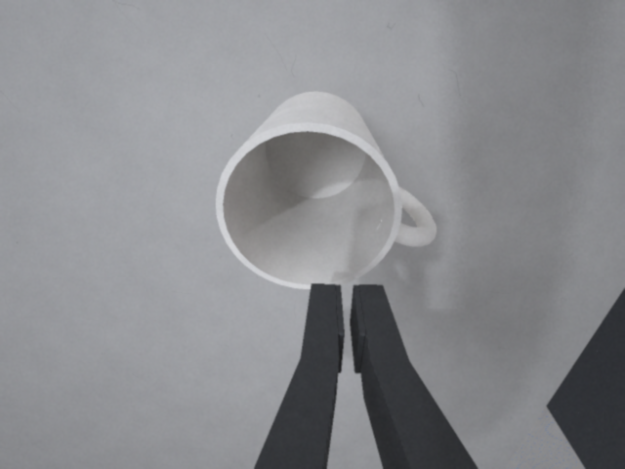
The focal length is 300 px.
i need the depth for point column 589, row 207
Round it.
23 centimetres
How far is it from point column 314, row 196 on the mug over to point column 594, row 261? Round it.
25 centimetres
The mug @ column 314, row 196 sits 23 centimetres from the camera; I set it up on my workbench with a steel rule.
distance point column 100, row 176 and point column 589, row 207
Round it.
38 centimetres
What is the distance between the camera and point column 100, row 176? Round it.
23 centimetres
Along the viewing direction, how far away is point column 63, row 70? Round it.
20 centimetres
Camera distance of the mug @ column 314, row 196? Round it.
23 centimetres
